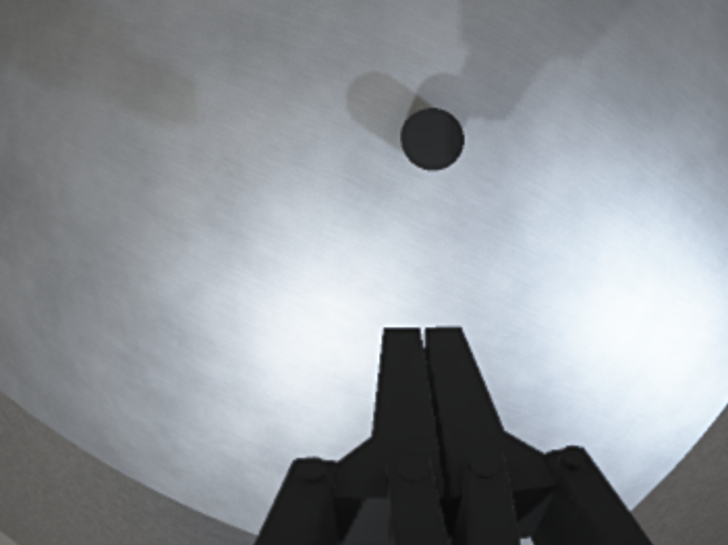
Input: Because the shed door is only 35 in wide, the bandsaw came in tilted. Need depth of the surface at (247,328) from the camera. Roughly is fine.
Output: approx. 9 in
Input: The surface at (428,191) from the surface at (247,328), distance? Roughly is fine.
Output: approx. 5 in
